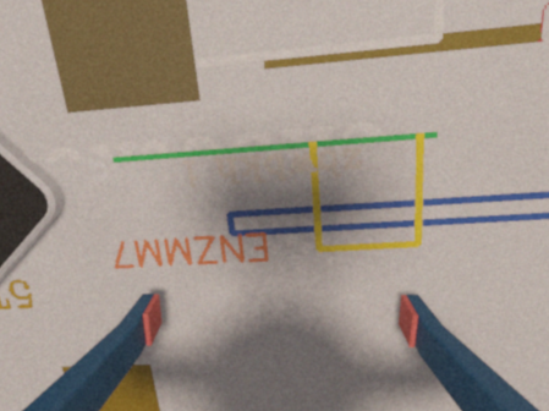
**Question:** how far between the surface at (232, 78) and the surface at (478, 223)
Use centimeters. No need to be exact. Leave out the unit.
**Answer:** 11

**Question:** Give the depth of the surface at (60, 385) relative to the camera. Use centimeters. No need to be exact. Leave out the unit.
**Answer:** 11

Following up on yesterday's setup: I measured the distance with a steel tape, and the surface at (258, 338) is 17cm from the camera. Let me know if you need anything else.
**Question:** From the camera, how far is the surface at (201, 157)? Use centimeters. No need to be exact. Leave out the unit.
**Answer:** 15

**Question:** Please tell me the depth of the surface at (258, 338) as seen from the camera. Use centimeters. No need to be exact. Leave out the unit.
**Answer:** 17

